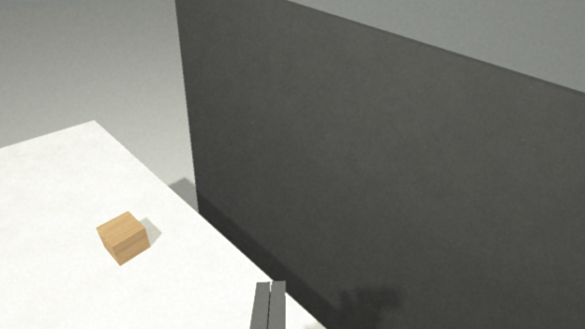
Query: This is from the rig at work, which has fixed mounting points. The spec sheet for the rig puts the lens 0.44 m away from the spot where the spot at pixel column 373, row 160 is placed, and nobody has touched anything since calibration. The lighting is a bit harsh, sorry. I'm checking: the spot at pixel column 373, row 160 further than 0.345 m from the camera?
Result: yes
